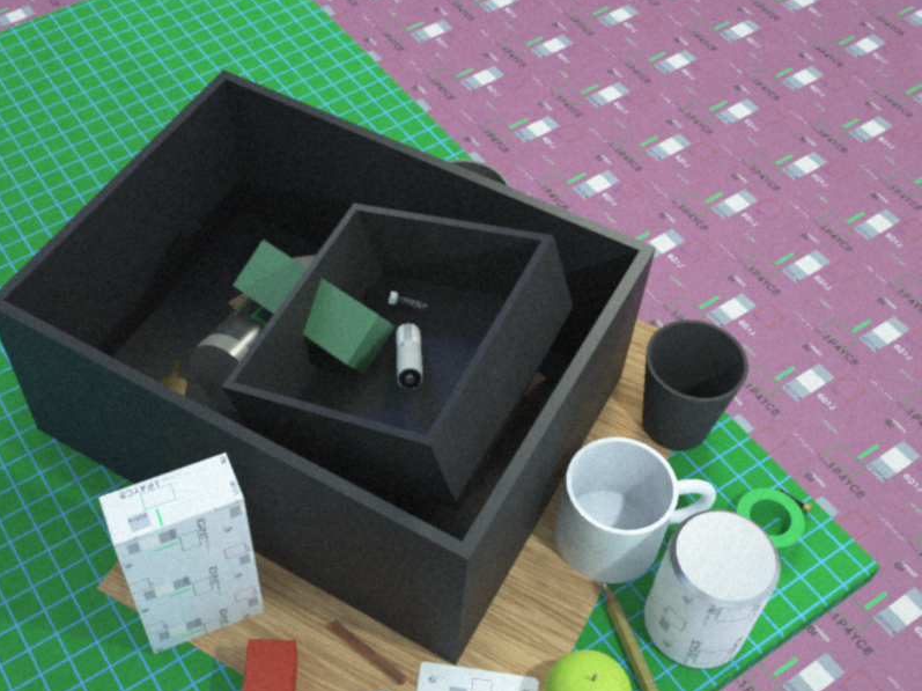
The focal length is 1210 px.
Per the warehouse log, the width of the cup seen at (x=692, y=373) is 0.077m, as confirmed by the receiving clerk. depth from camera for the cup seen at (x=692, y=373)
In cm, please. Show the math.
Real span: about 7.7 cm (your figure)
Edge pixels: (645, 355), (724, 410)
Span in the image = sqrt((724 - 645)^2 + (410 - 355)^2) = 96 px
Distance from the camera = focal length * real span / span in the image = 1210 * 7.7 / 96 = 97.1 cm
